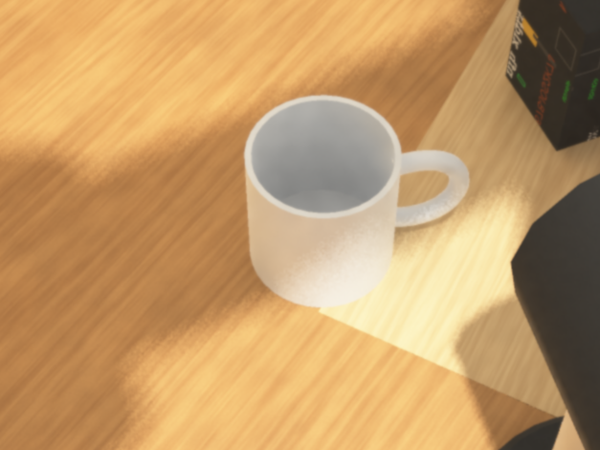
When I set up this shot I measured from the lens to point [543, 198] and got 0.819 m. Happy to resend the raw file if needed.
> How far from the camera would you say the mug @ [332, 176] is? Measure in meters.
0.806 m
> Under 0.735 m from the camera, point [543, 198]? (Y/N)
N
